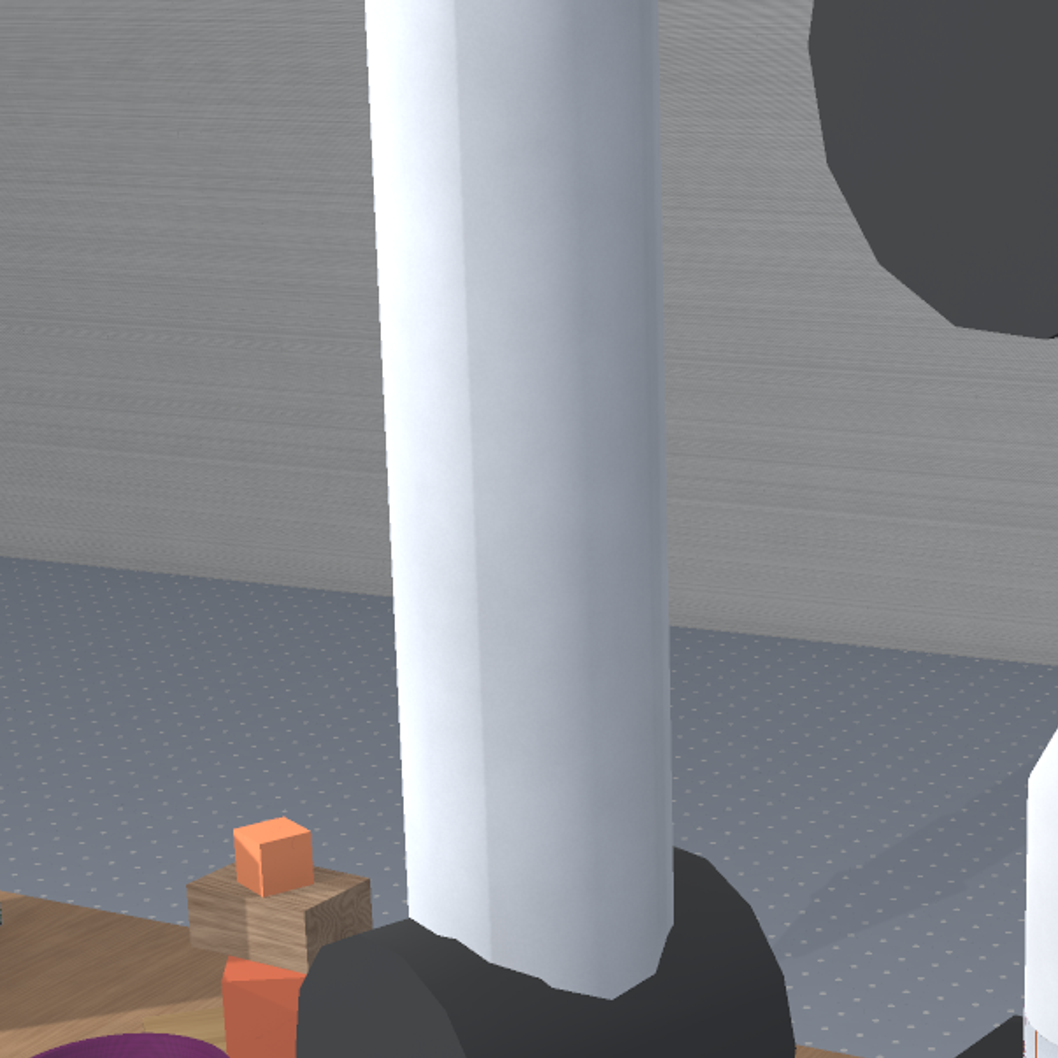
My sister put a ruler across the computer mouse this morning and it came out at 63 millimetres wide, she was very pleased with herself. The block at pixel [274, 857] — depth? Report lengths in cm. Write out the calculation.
Actual size ≈ 3.1 cm
Opposite edges: (235, 859), (310, 854)
Apparent size = √((310 − 235)² + (859 − 854)²) = 75 px
Focal length ≈ 2570 px
Distance = focal length × actual size ÷ apparent size = 2570 × 3.1 ÷ 75 = 106.2 cm
